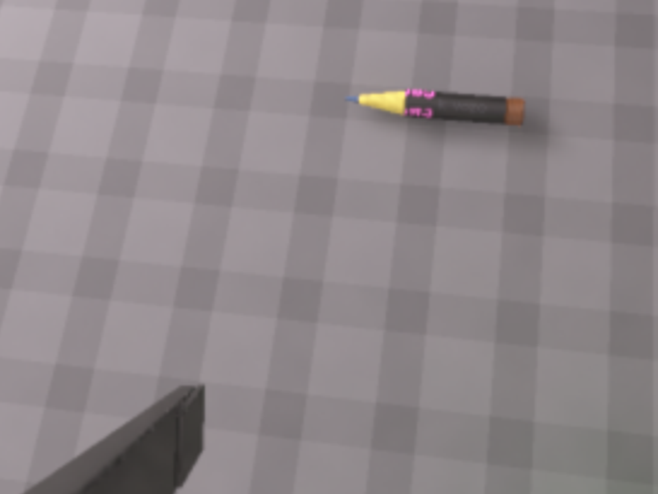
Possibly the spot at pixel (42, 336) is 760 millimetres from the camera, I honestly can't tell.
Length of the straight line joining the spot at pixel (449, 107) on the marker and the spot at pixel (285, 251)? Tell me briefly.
About 102 millimetres, straight-line.
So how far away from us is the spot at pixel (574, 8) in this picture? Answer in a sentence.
It's 372 millimetres away.
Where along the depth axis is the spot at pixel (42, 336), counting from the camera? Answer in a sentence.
The spot at pixel (42, 336) sits about 383 millimetres away.
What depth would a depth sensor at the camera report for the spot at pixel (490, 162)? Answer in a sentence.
The camera is 364 millimetres from the spot at pixel (490, 162).
